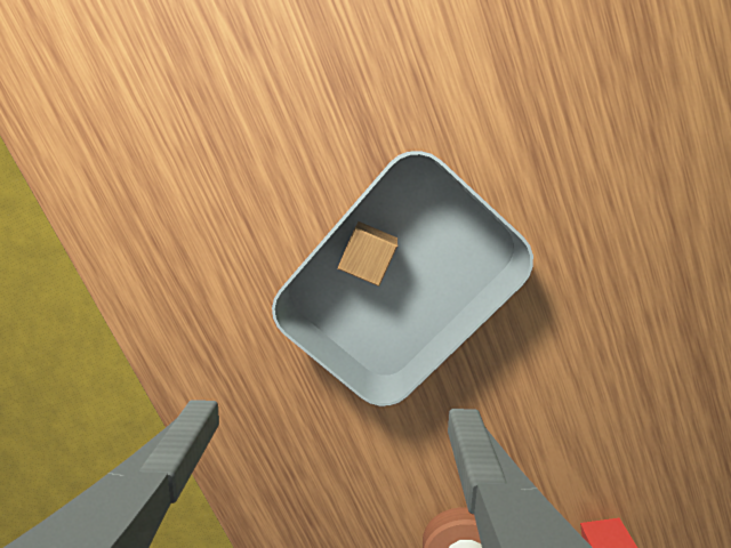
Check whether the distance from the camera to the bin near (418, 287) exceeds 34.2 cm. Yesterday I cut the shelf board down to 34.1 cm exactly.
yep
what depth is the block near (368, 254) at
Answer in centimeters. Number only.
38.6
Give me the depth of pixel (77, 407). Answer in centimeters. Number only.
144.7
